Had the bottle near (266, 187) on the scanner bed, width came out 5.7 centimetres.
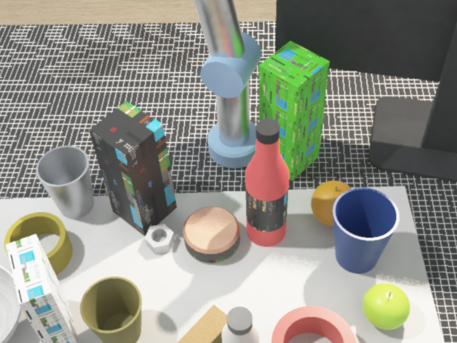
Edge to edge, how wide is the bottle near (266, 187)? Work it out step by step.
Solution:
Physical size = 5.7 cm (your figure)
Answer: 5.7 cm
